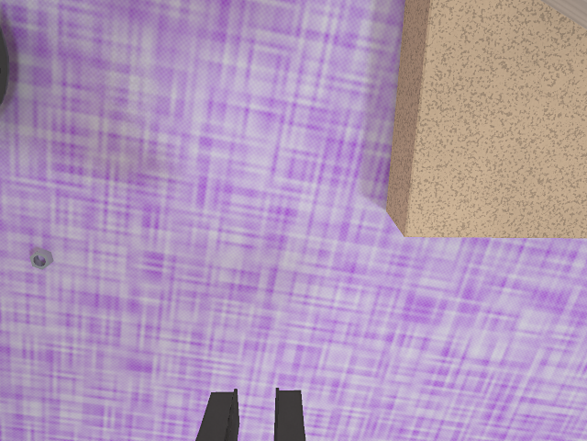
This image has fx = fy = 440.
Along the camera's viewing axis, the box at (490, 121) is 18.6 centimetres out.
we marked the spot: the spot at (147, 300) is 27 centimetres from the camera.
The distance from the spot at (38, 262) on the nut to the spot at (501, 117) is 26 centimetres.
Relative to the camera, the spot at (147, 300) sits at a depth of 27 centimetres.
